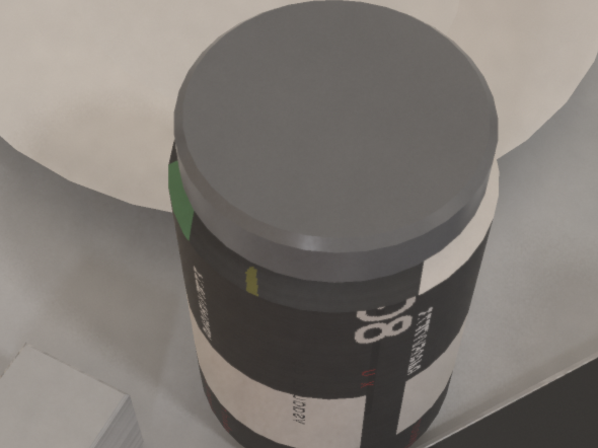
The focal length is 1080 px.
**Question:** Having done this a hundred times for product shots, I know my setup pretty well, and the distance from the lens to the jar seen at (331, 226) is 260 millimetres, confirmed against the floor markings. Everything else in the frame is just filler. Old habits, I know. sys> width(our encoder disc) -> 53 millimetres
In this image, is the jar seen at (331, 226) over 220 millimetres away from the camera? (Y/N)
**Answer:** Y

